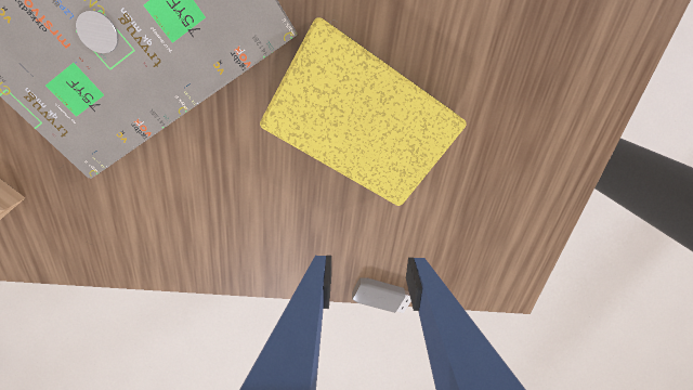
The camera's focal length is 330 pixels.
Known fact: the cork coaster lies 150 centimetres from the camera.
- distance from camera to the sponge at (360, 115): 19.7 centimetres
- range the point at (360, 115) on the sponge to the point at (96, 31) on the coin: 15.3 centimetres
